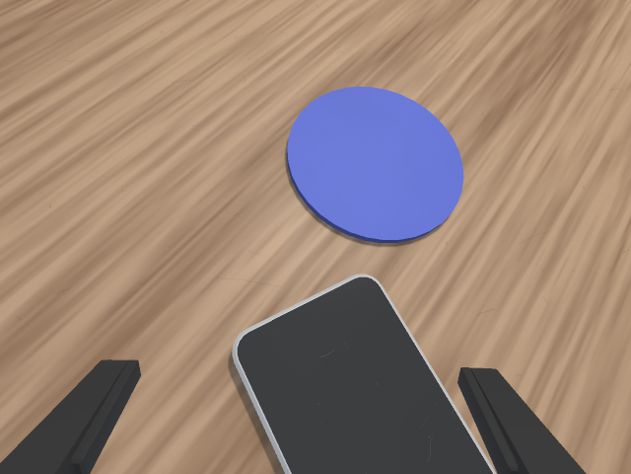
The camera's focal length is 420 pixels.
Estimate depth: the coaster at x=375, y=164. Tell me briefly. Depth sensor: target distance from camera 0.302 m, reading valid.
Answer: From what you told me, 0.302 m.
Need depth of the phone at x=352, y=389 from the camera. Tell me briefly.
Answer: That's 0.23 m.
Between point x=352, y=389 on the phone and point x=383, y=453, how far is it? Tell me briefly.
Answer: I get 0.035 m.
